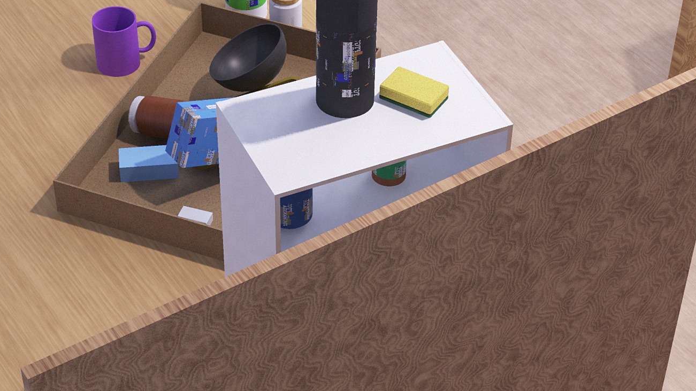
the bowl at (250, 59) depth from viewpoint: 3.1 metres
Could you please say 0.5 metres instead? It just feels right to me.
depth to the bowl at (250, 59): 3.1 metres
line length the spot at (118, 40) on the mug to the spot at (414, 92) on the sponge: 1 metre
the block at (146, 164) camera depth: 2.9 metres
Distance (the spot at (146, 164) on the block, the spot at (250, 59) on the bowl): 0.3 metres
